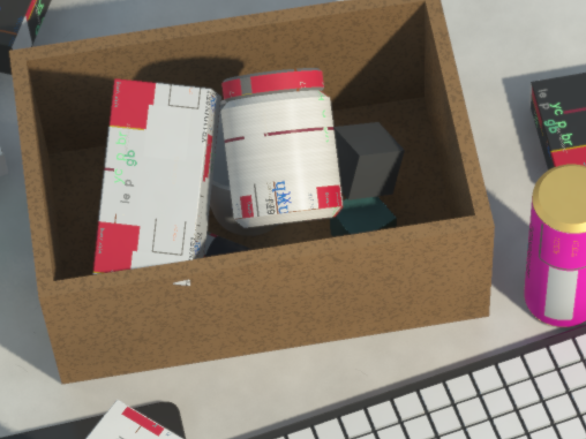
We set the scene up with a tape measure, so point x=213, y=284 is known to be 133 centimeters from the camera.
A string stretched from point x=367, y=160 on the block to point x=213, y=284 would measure 13 centimeters.
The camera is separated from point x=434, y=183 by 146 centimeters.
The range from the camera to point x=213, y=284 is 133 centimeters.
